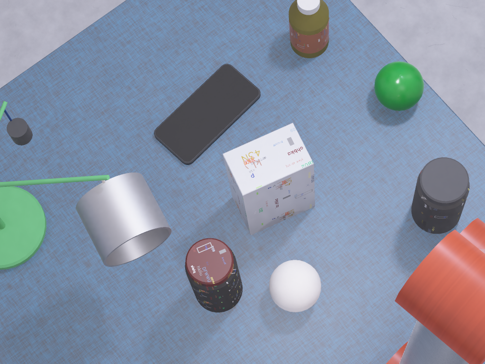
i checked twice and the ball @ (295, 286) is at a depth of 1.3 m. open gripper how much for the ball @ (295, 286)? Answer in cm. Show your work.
Depth = 130.0 cm (given)
Edge pixels: (276, 267), (313, 304)
Apparent span = sqrt((313 - 276)^2 + (304 - 267)^2) = 52 px
Focal length: about 1170 px
Real span = depth * apparent span / focal length = 130.0 * 52 / 1170 = 5.8 cm
